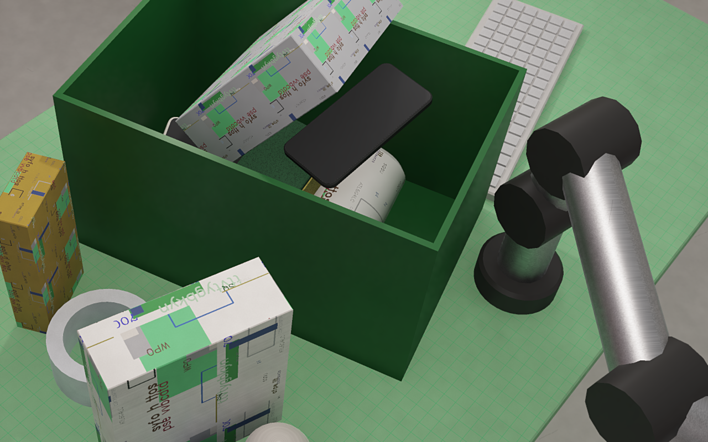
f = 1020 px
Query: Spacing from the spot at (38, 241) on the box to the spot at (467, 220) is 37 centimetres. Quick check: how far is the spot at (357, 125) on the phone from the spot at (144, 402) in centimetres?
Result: Around 30.7 centimetres.
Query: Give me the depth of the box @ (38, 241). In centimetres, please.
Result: Around 81.4 centimetres.
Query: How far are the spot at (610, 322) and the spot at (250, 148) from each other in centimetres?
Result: Around 31.4 centimetres.
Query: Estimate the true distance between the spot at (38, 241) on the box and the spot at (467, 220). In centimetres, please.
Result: 37 centimetres.
